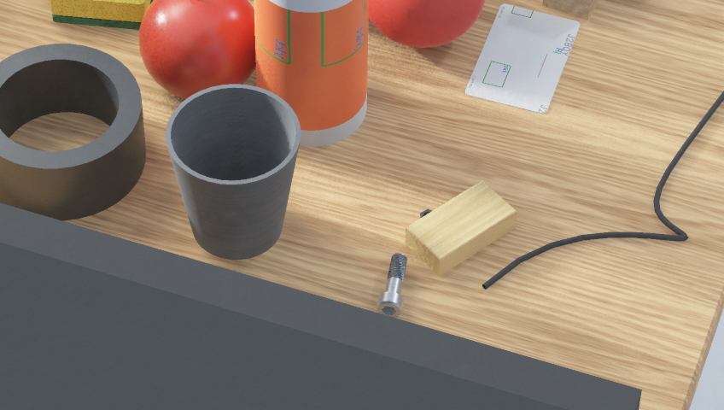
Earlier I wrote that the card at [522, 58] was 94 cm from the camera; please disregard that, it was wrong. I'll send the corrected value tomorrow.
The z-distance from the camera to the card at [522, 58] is 160 cm.
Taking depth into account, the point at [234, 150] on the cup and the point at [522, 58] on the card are 22 cm apart.
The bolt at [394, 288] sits 147 cm from the camera.
